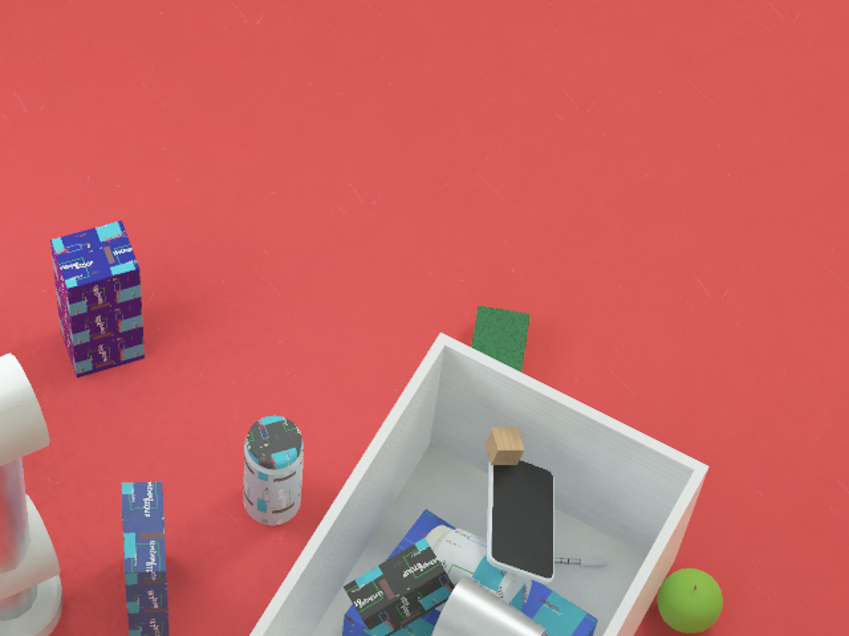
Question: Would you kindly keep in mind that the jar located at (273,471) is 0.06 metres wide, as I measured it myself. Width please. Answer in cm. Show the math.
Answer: Real size = 6.0 cm (from the question)
Answer: 6.0 cm
